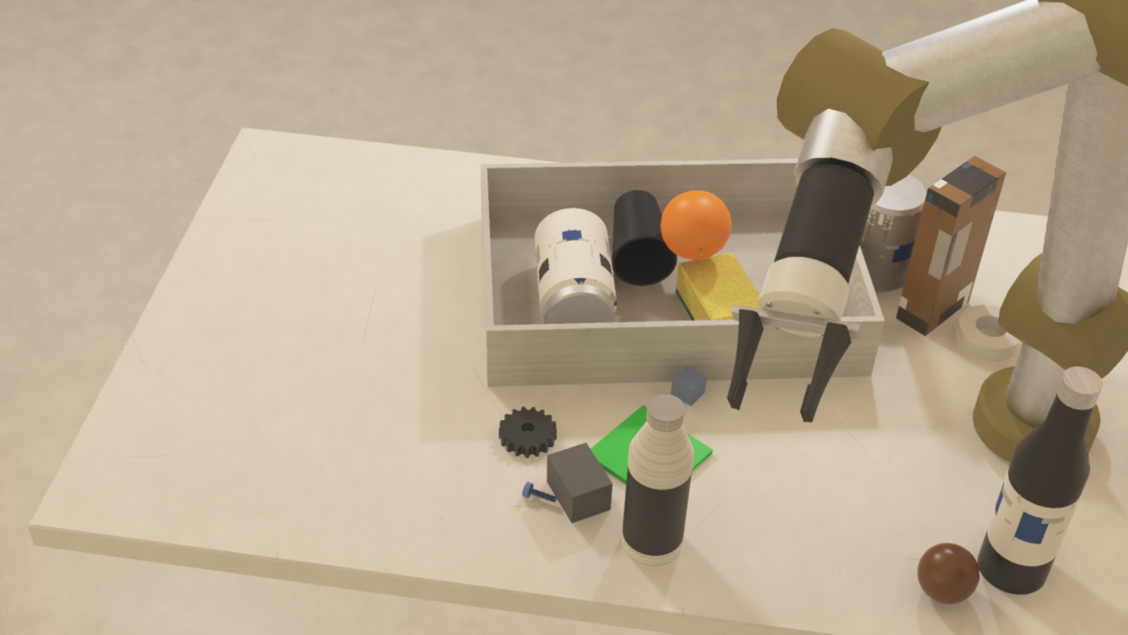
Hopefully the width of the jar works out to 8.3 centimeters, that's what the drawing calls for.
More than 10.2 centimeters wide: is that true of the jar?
no
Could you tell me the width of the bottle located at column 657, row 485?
about 5.2 centimeters
